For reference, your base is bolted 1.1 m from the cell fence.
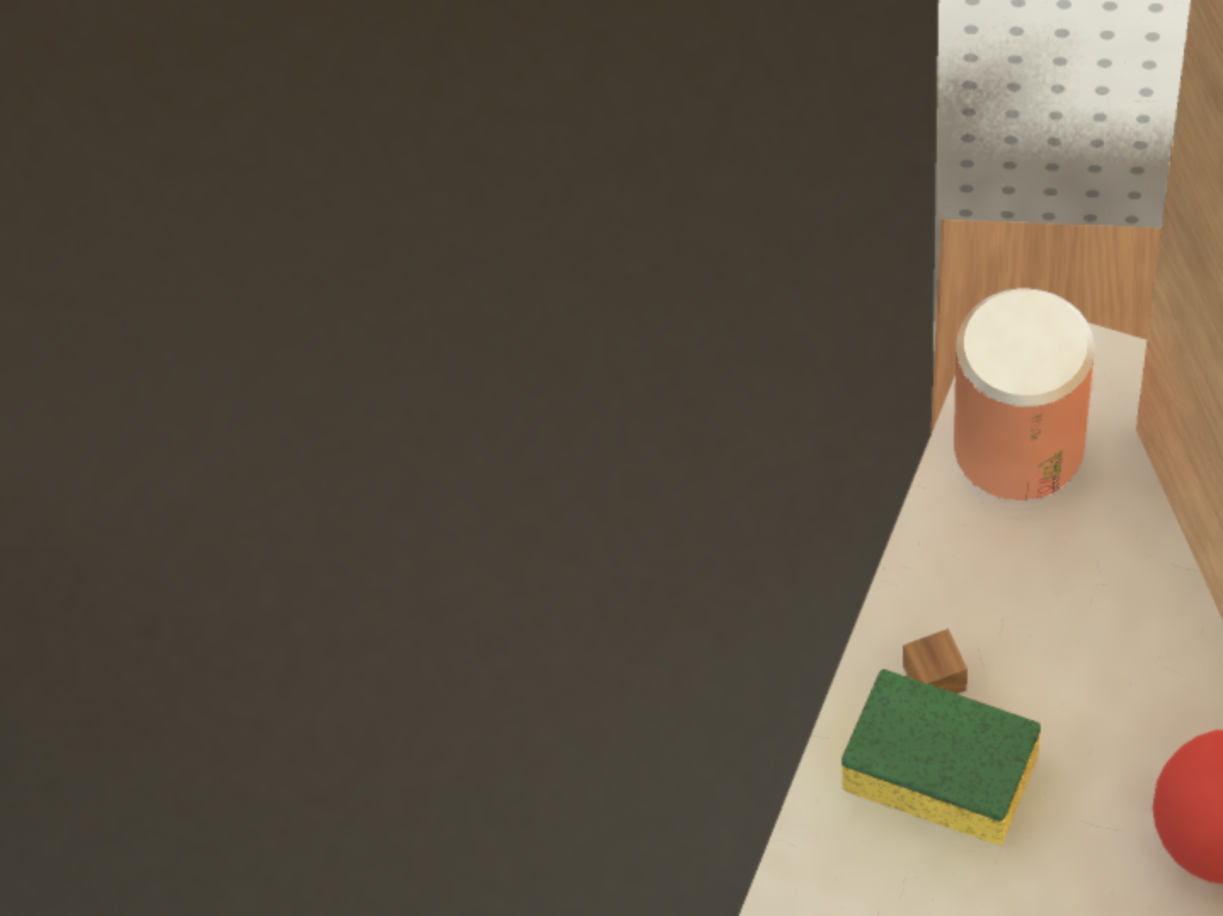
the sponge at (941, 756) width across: 0.07 m.
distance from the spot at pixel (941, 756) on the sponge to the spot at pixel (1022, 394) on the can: 0.2 m.
